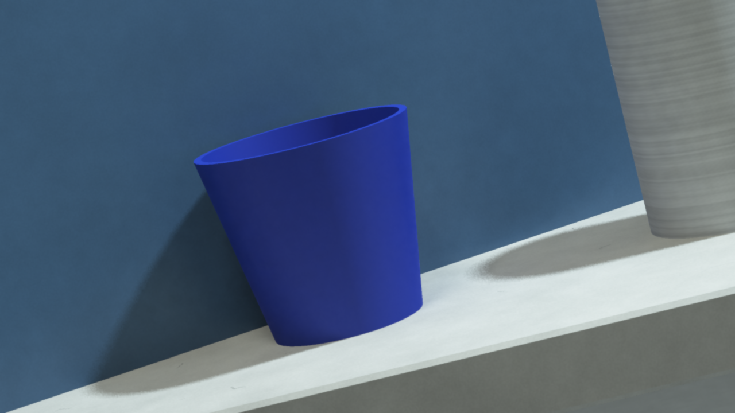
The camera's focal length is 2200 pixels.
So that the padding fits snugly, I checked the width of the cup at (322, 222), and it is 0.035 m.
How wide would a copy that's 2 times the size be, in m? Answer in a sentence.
It works out to 0.07 m.

